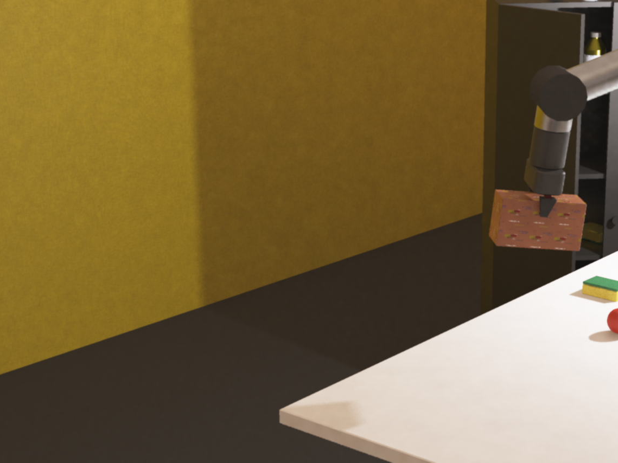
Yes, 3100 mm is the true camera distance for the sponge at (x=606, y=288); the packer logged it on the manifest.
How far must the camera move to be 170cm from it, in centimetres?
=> 140cm
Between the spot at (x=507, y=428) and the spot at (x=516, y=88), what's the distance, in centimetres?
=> around 164cm
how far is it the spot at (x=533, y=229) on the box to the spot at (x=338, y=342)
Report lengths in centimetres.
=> around 227cm
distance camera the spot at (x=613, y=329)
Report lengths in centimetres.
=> around 288cm
